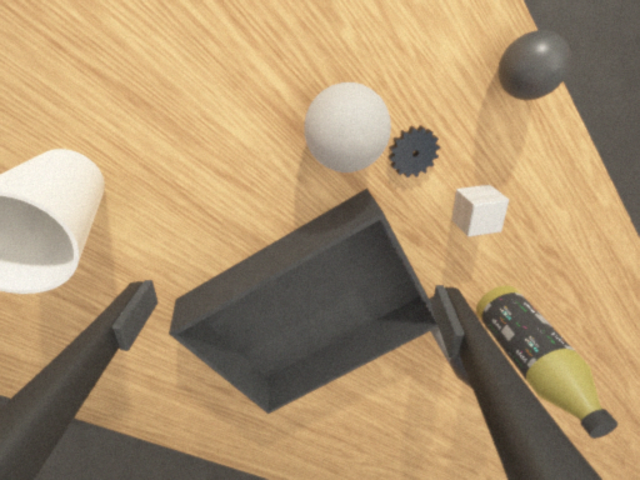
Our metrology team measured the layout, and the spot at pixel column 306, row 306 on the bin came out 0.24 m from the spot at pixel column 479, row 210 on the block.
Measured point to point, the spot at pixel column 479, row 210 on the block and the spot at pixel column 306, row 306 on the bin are 0.24 m apart.
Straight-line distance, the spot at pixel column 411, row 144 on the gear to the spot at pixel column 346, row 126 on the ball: 0.12 m.
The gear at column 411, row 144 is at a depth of 0.4 m.
